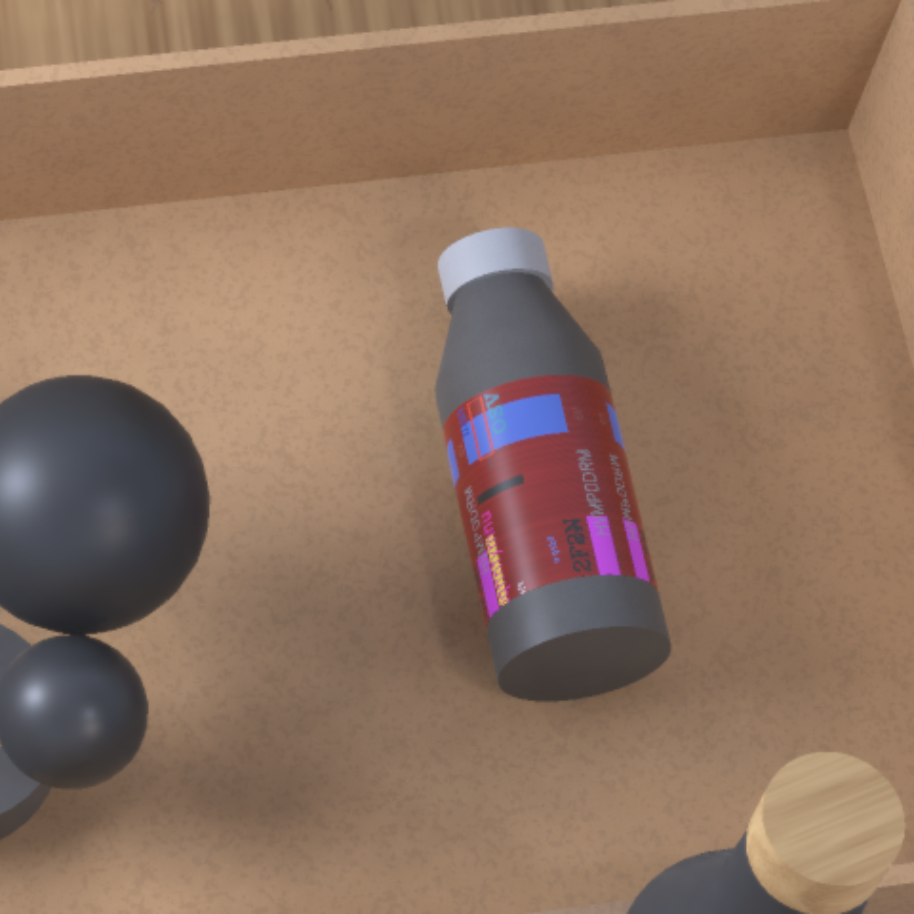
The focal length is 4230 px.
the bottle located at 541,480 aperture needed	4.6 centimeters.
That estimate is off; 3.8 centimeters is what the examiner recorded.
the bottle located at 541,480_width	3.8 centimeters.
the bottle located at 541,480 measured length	10.8 centimeters.
